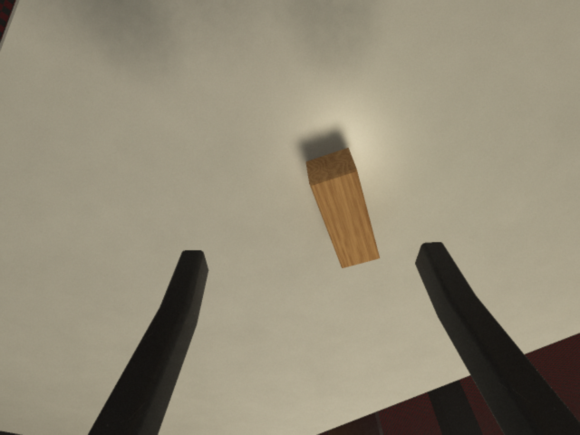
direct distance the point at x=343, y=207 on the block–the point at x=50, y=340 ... 363 millimetres
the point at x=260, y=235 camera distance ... 273 millimetres
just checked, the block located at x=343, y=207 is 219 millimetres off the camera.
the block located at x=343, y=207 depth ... 219 millimetres
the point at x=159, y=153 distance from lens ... 221 millimetres
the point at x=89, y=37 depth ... 175 millimetres
